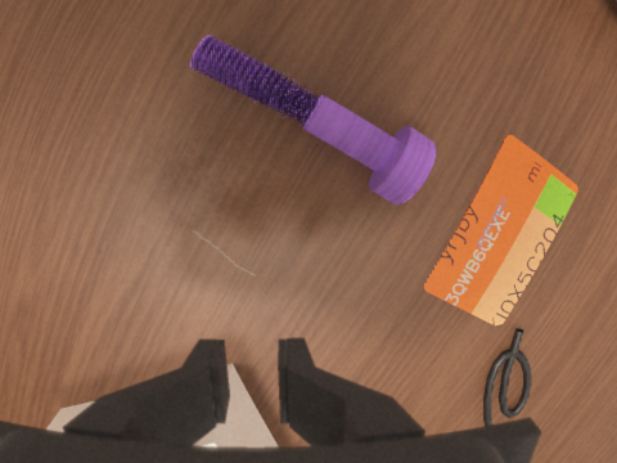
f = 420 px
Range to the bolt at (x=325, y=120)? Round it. Looks like 15 centimetres.
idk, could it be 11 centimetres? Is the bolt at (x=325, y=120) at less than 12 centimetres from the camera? no
